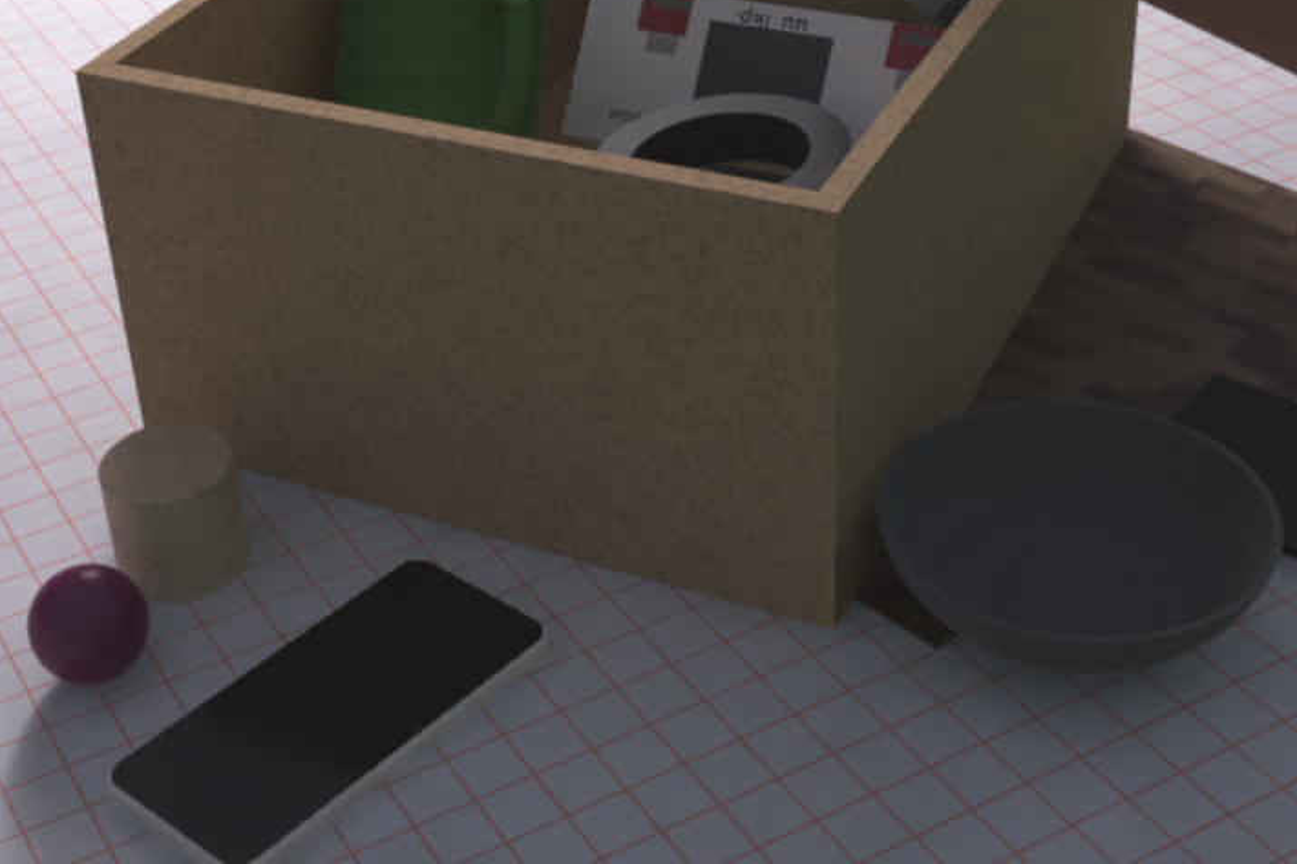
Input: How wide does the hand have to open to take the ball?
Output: Around 4.1 cm.
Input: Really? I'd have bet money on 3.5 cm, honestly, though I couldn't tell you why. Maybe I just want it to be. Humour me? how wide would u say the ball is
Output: Around 4.1 cm.
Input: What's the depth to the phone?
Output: Around 74.5 cm.
